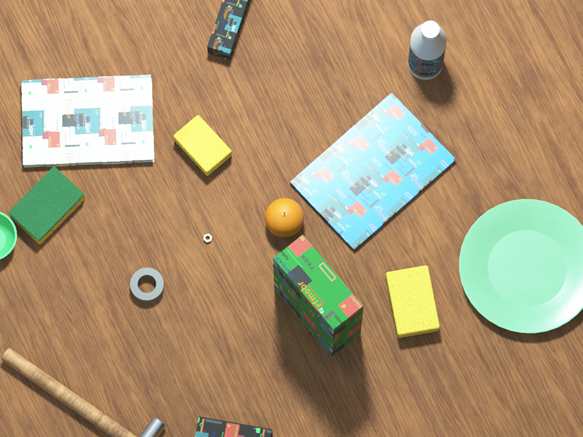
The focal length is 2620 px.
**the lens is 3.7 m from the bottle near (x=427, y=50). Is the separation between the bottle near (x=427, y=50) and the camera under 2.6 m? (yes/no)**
No.

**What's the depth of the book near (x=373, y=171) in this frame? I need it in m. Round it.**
The depth is 3.8 m.

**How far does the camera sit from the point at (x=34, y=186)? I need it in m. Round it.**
It's 3.7 m away.

